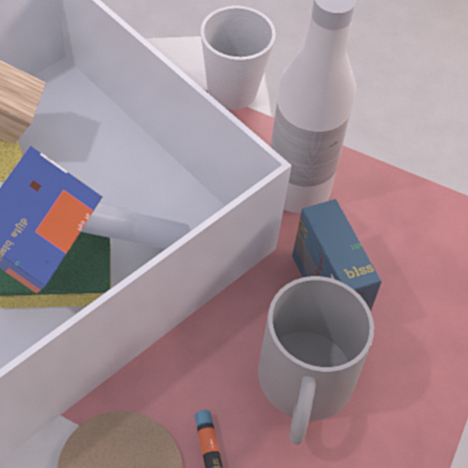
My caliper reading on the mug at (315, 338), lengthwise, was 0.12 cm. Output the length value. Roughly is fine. It looks closer to 0.12 m, so I'd double-check that 0.12 cm.
